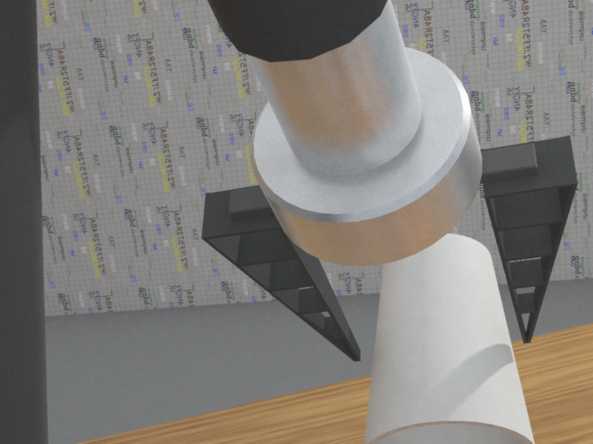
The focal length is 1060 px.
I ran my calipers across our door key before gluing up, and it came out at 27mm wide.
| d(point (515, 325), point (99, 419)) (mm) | 1157 |
